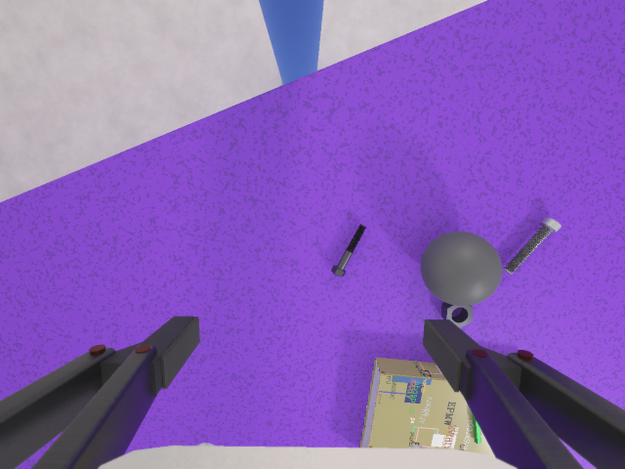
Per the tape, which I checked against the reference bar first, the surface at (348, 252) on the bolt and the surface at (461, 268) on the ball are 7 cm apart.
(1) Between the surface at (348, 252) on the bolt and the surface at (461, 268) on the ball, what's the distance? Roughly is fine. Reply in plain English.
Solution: I'll go with the given 7 cm.
